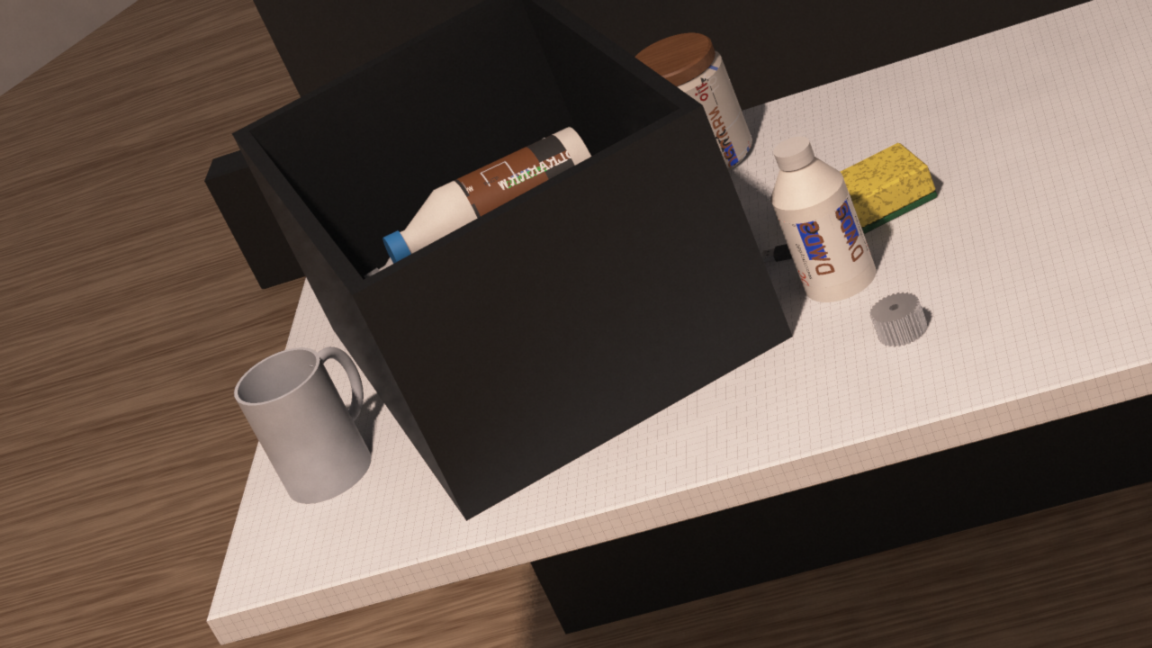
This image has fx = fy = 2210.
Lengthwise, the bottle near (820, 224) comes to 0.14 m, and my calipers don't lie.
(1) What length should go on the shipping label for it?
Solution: 0.14 m
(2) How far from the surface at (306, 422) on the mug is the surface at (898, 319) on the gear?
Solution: 0.49 m
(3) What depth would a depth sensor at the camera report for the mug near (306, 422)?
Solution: 1.8 m
